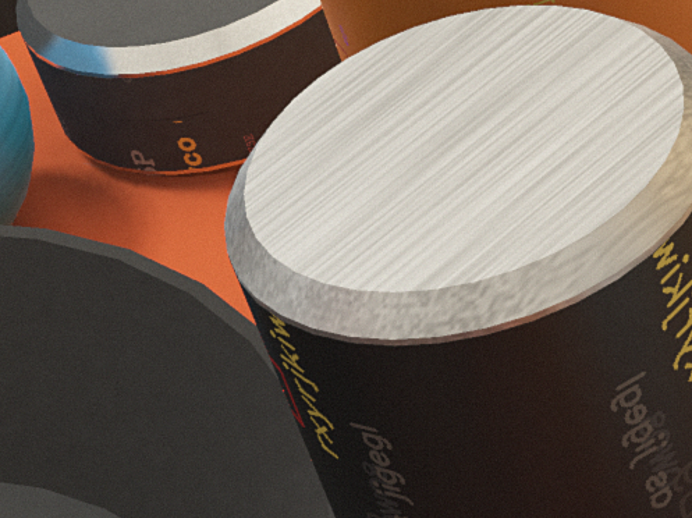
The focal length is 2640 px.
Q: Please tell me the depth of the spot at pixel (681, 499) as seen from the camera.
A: about 13.2 inches
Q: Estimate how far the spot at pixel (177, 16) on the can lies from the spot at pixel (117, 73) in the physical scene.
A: about 0.7 inches
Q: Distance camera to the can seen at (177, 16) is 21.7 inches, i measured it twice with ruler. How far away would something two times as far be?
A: 43.4 inches
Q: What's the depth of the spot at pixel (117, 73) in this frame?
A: about 21.6 inches
